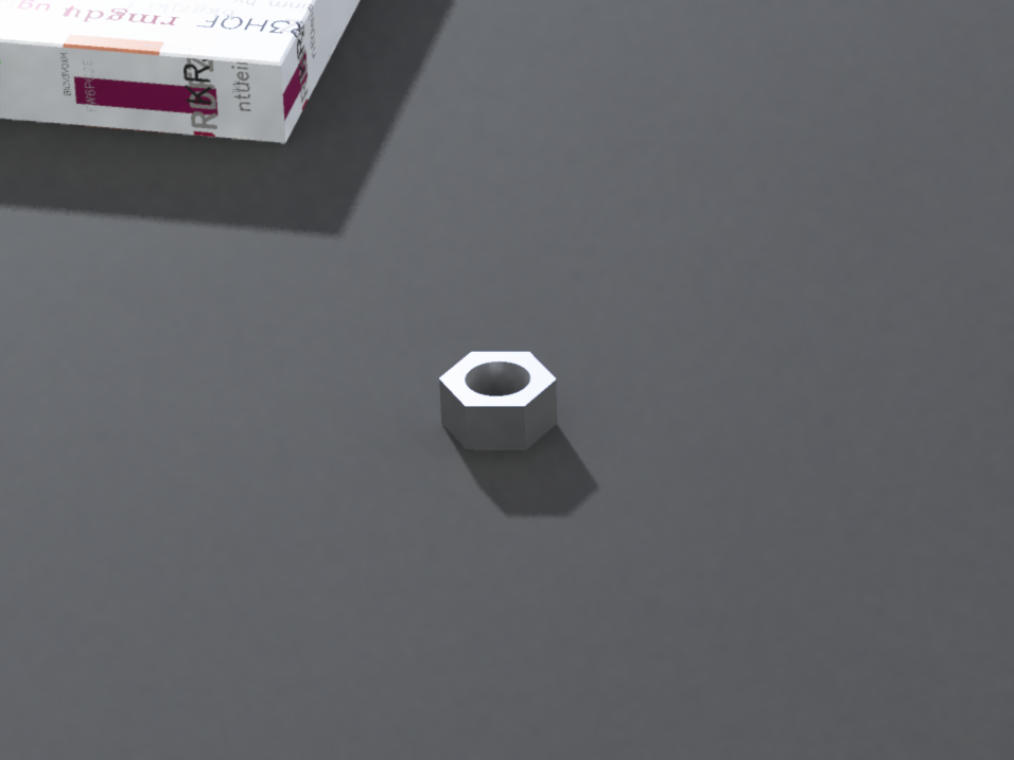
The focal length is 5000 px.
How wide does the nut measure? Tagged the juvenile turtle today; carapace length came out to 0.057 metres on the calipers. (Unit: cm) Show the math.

Depth ≈ 126.5 cm
Opposite edges: (440, 401), (556, 401)
Size in pixels = 556 - 440 = 116 px
Real size = depth * size in pixels / focal length = 126.5 * 116 / 5000 = 2.9 cm
